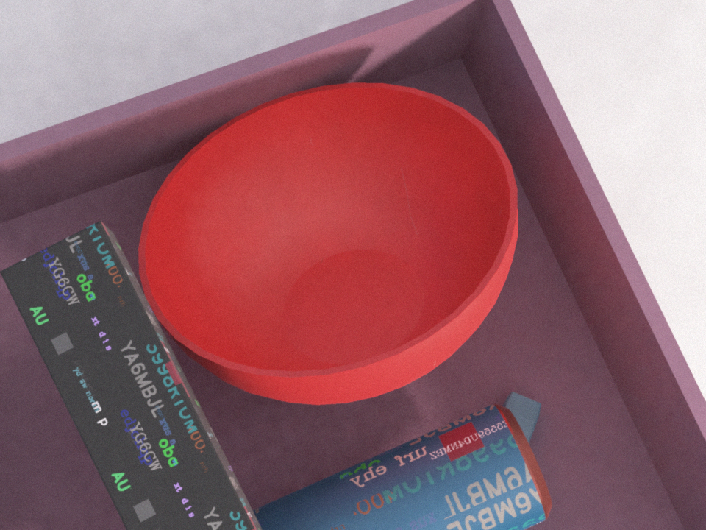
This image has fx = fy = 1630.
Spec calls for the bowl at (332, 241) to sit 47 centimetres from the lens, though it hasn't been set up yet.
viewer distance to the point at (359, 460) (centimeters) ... 73.2
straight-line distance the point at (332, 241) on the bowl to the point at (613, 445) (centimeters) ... 15.9
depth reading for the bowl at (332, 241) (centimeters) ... 75.6
